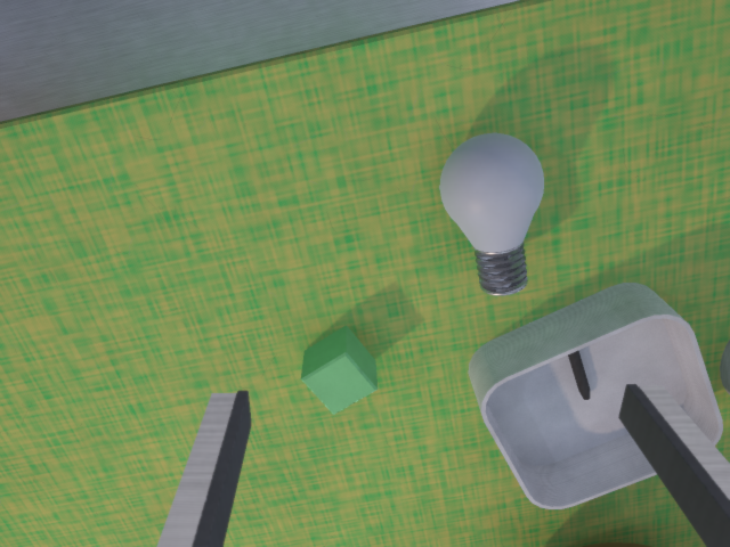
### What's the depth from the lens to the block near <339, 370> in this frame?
31.4 cm

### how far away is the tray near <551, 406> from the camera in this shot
36.5 cm

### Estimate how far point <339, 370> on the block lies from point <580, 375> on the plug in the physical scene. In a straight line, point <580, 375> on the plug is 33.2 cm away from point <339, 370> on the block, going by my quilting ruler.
33.2 cm

